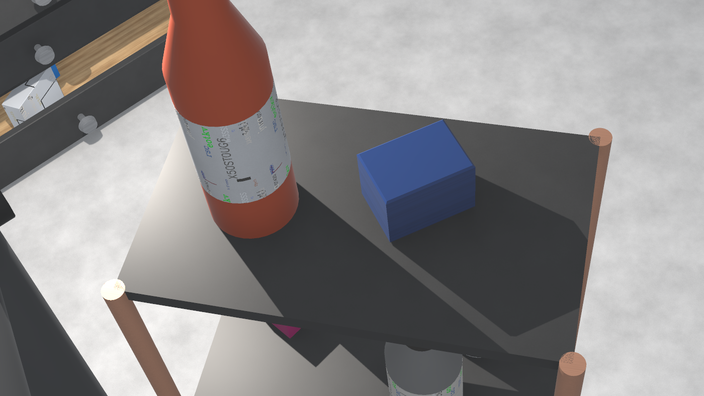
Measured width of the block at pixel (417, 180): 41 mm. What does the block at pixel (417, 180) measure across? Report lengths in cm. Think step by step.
Physical span: about 4.1 cm (your figure)
There's nothing to calculate: the width is 4.1 cm.
